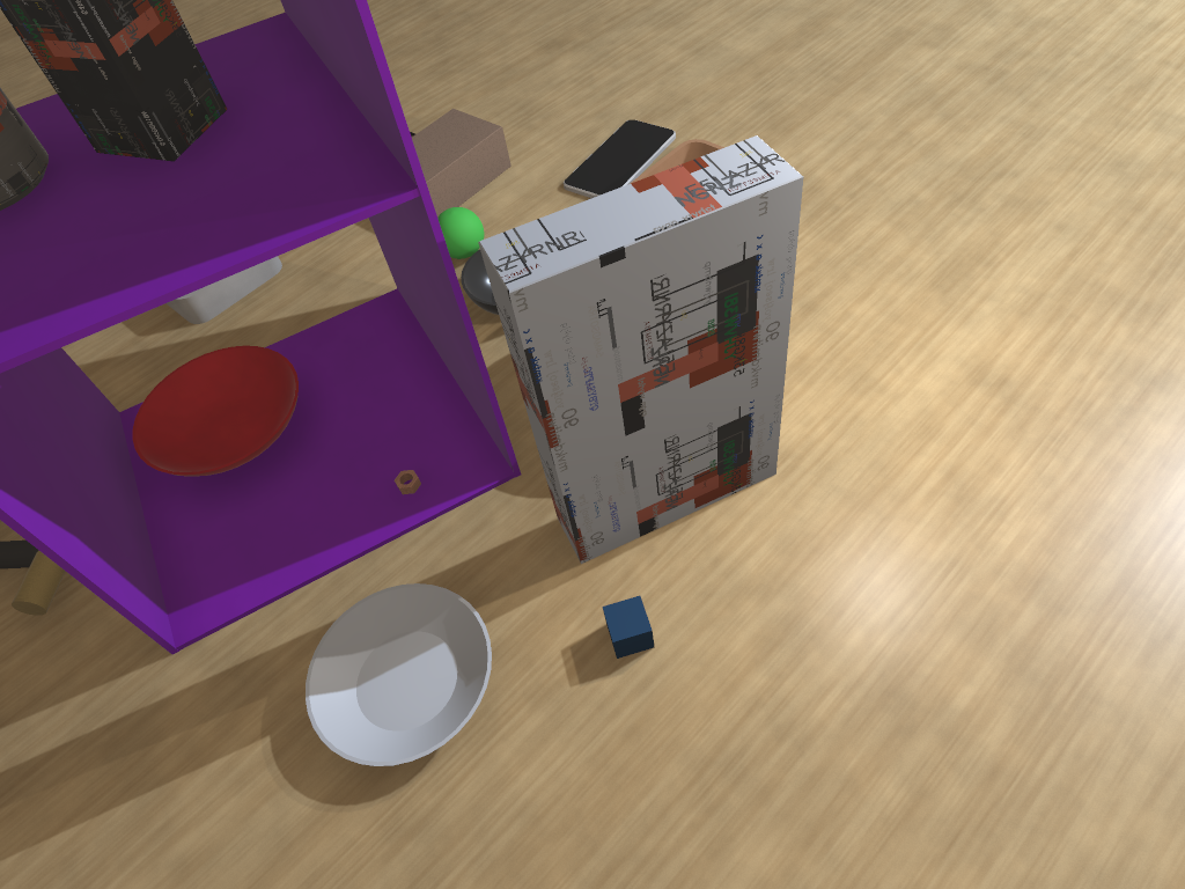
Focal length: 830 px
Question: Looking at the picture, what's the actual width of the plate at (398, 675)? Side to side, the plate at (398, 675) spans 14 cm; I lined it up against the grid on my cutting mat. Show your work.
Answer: Real span = 14.0 cm (as stated)
No estimate is needed, so the answer is 14.0 cm.
